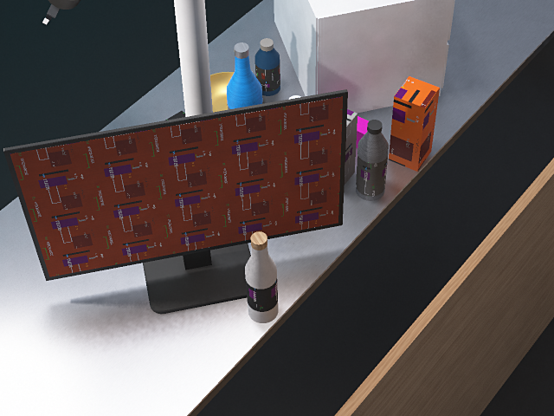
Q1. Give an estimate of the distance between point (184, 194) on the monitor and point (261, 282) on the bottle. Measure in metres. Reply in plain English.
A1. The Euclidean distance from point (184, 194) on the monitor to point (261, 282) on the bottle measures 0.22 m.

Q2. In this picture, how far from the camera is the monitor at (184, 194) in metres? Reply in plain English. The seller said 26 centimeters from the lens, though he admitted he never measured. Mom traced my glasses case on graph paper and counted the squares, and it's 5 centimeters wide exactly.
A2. The depth of the monitor at (184, 194) is 1.9 m.

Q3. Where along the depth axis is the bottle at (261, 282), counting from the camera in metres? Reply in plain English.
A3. The bottle at (261, 282) sits 1.91 m from the camera.

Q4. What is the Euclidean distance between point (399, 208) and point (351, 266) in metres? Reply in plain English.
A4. The straight-line distance between point (399, 208) and point (351, 266) is 0.26 m.

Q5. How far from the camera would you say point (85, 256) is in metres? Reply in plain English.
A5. Point (85, 256) sits 1.97 m from the camera.

